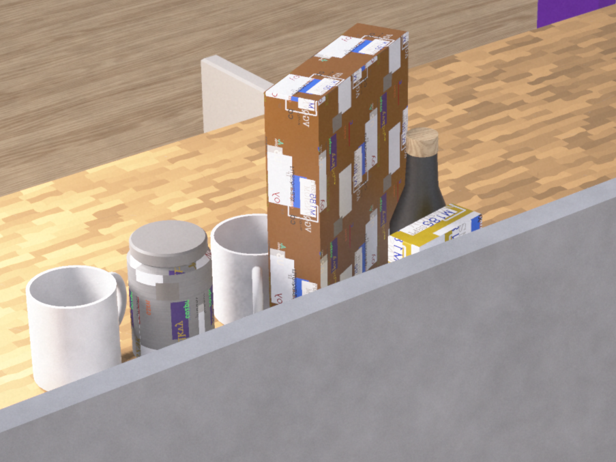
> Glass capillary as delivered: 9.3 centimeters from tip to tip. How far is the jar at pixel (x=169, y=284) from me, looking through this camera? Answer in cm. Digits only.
192
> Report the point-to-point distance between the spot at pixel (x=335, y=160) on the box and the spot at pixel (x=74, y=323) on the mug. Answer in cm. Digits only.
29
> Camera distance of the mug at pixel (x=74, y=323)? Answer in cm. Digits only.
190
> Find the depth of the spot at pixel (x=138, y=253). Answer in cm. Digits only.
192
